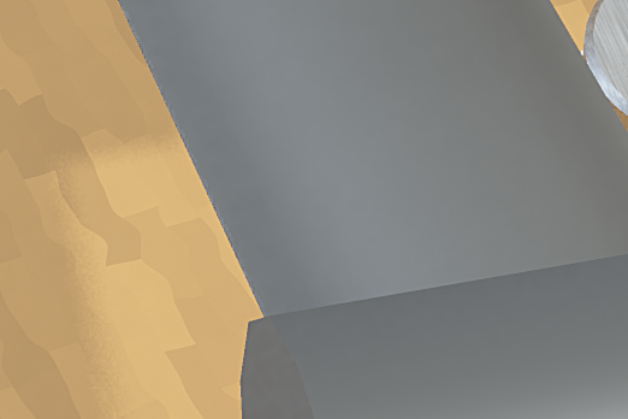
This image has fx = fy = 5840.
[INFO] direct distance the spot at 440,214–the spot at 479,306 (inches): 2
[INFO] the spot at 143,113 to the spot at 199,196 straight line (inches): 1.3
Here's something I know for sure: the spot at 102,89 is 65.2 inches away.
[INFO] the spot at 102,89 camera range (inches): 65.2
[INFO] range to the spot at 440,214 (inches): 44.6
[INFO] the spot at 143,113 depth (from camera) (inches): 65
